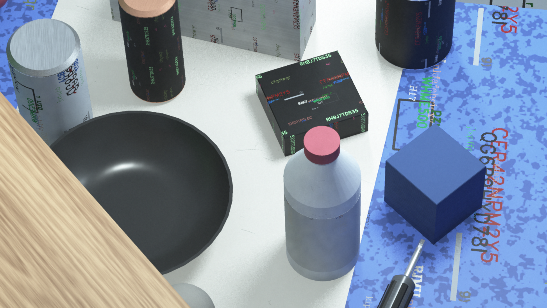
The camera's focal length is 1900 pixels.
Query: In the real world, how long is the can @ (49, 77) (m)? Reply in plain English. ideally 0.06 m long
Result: Along its longest axis, the can @ (49, 77) measures 0.11 m.
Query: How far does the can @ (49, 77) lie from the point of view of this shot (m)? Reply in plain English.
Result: The range from the camera to the can @ (49, 77) is 1.67 m.
